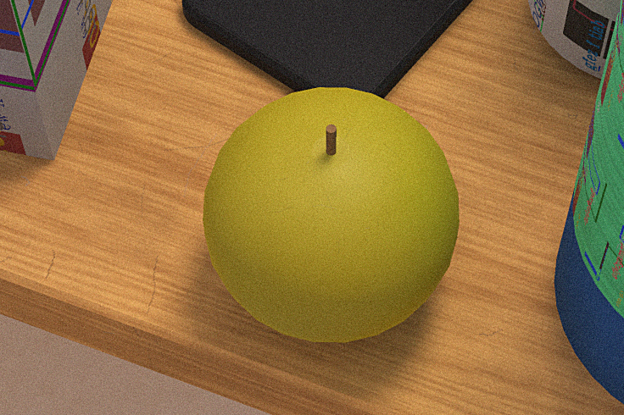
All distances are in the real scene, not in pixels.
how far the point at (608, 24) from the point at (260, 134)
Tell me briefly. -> Estimated: 11.3 centimeters.
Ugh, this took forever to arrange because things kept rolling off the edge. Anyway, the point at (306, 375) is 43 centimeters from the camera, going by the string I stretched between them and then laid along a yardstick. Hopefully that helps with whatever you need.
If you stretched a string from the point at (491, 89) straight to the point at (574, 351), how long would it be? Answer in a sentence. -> It comes to 8.9 centimeters.
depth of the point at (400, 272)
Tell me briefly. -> Depth: 39.4 centimeters.
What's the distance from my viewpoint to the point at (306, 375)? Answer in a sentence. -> That's given as 43 centimeters.
